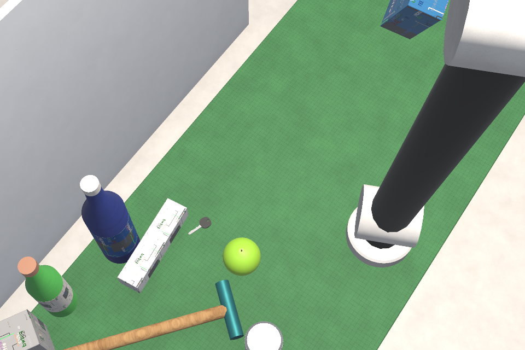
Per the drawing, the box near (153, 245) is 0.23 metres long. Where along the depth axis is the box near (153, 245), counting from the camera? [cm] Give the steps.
True size ~ 23.0 cm (as stated)
Edge pixels: (128, 286), (178, 204)
Size in the image = sqrt((178 - 128)**2 + (286 - 204)**2) = 96 px
Focal length ~ 700 px
Distance from the camera = focal length * true size / size in the image = 700 * 23.0 / 96 = 167.7 cm
